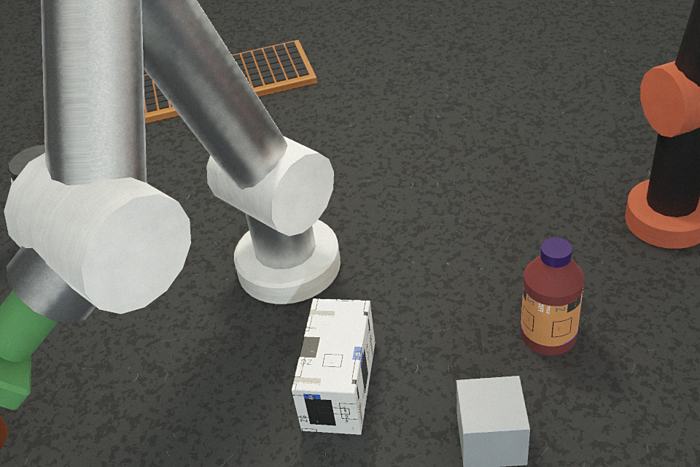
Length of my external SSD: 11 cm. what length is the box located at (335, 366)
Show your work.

Distance ≈ 85.3 cm
Endpoints: (323, 431), (343, 300)
Apparent span = √((343 - 323)² + (431 - 300)²) = 133 px
Focal length ≈ 820 px
True span = distance × apparent span / focal length = 85.3 × 133 / 820 = 13.8 cm
